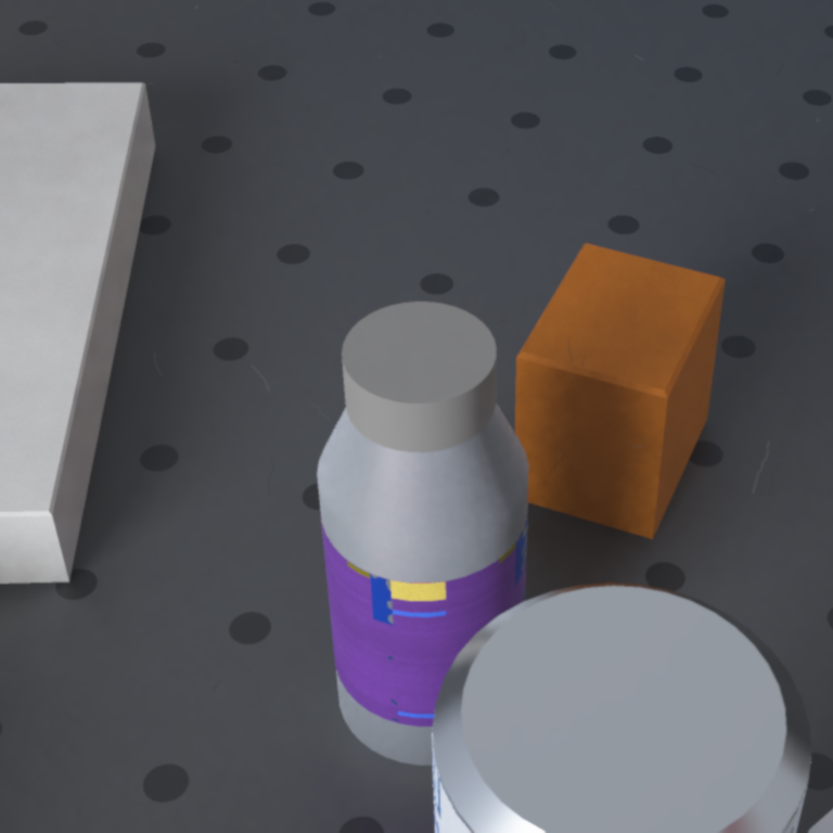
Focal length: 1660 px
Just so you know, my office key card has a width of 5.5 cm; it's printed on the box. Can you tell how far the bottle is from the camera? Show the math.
True size ~ 4.2 cm
Edges: (322, 533), (526, 533)
Size in the image = 526 - 322 = 204 px
Depth = focal length * true size / size in the image = 1660 * 4.2 / 204 = 34.2 cm
